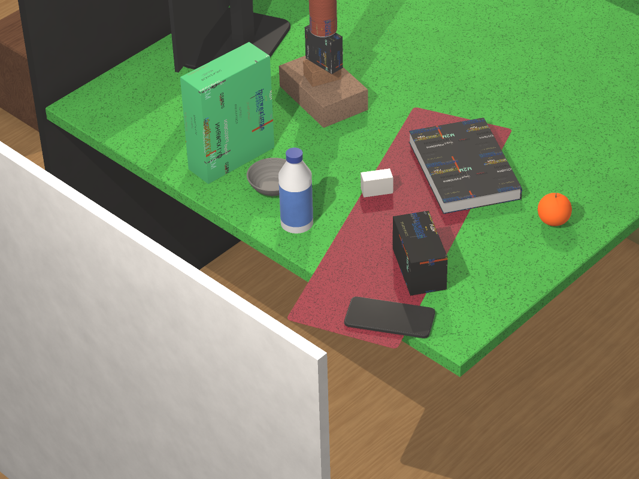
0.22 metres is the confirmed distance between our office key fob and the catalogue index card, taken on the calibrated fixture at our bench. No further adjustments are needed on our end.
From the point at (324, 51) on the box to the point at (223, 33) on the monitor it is 0.34 metres.
